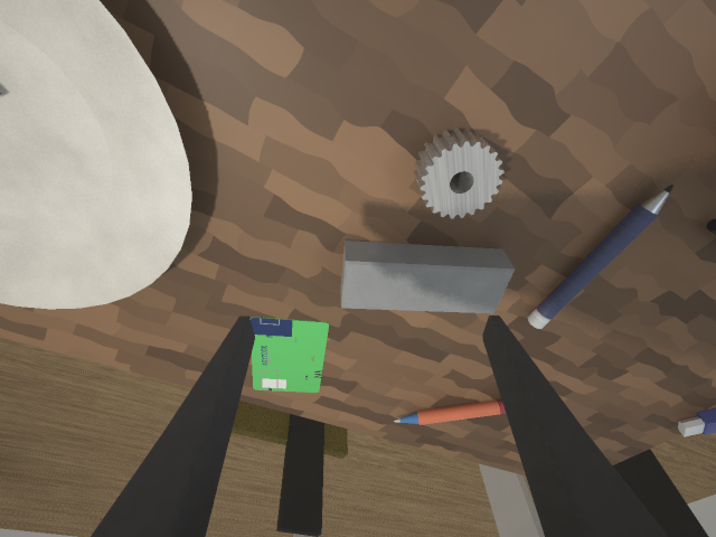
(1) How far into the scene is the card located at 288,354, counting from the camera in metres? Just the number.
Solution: 0.27
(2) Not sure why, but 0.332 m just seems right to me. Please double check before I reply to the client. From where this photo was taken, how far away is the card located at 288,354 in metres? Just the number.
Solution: 0.27
